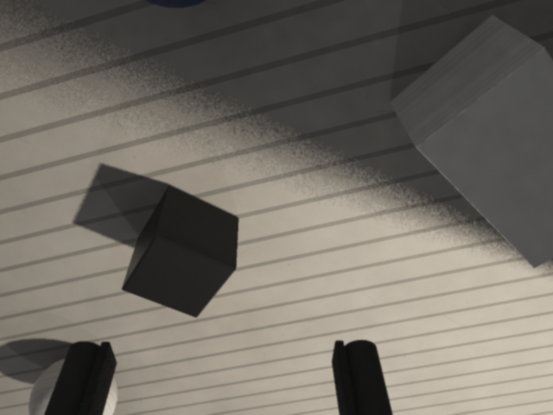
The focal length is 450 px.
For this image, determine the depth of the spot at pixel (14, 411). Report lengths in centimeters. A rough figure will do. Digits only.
43
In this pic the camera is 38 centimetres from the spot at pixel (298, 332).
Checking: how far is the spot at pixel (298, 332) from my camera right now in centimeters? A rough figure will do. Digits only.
38
